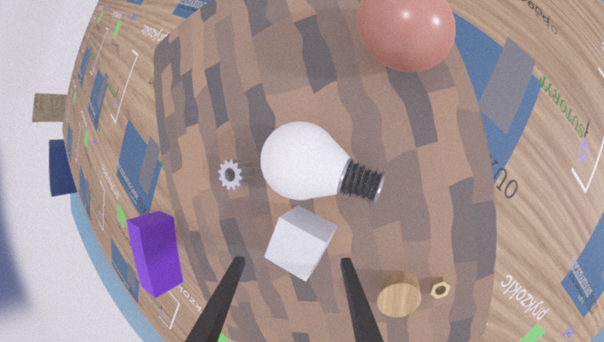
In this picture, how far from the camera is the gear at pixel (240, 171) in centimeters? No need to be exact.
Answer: Roughly 18 cm.
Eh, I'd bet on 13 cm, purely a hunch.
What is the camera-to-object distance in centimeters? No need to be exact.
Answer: The camera is 18 cm from the gear at pixel (240, 171).
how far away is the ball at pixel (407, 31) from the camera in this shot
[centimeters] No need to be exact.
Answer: The camera is 9 cm from the ball at pixel (407, 31).
